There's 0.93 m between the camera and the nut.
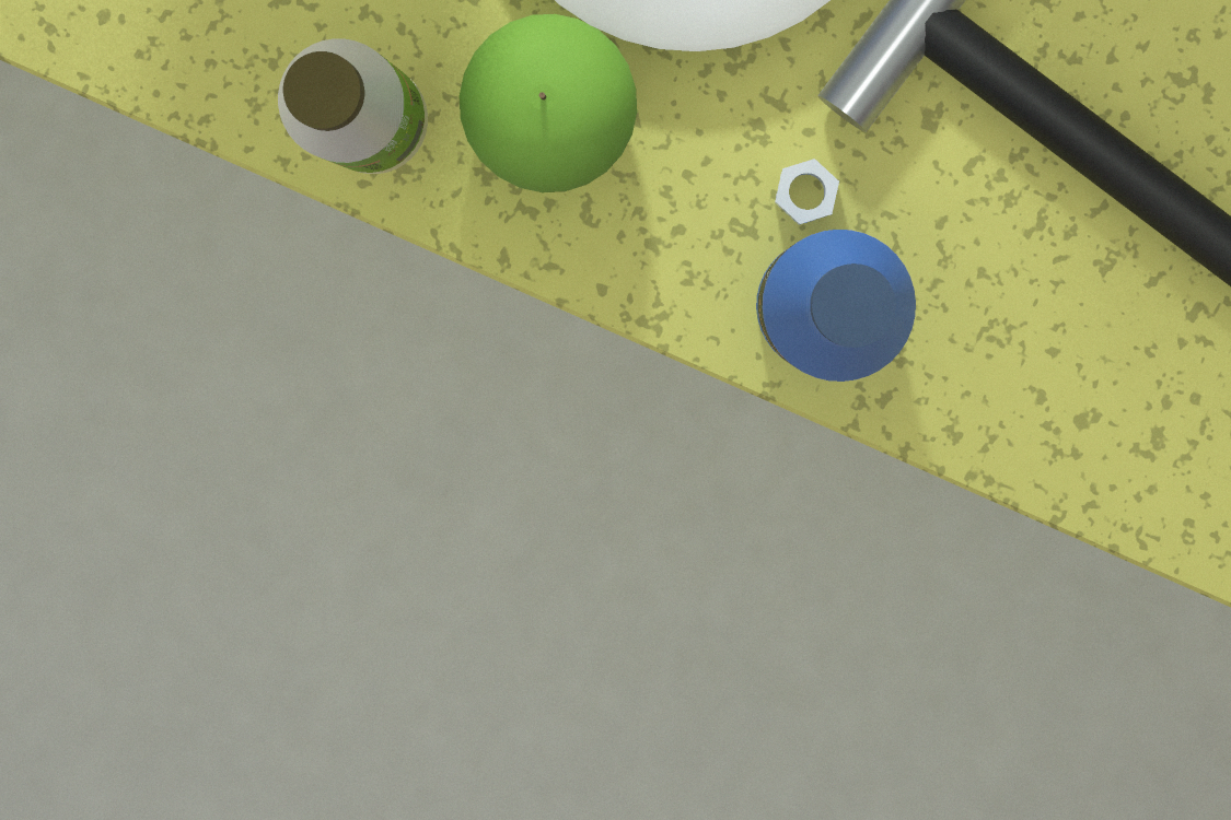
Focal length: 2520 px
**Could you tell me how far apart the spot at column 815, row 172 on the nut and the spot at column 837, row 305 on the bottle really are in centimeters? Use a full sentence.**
Taking depth into account, the spot at column 815, row 172 on the nut and the spot at column 837, row 305 on the bottle are 18.8 cm apart.

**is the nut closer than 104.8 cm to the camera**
Yes.

